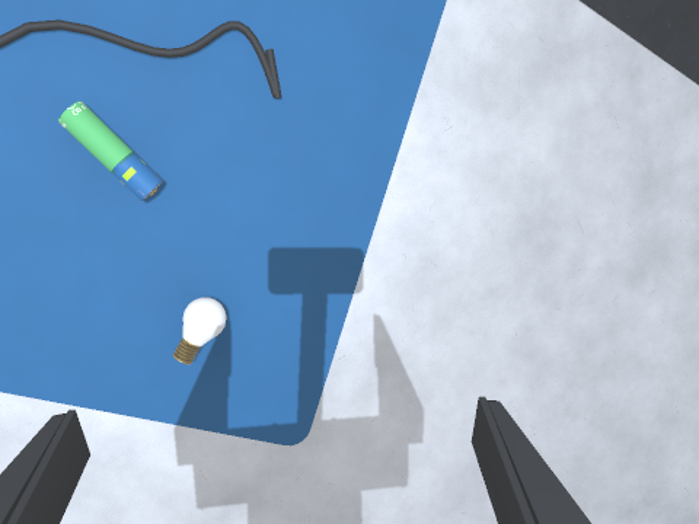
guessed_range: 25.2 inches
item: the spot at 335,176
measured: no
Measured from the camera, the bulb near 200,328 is 13.2 inches away.
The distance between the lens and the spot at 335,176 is 14.6 inches.
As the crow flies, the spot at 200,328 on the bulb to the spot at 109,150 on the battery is 4.7 inches.
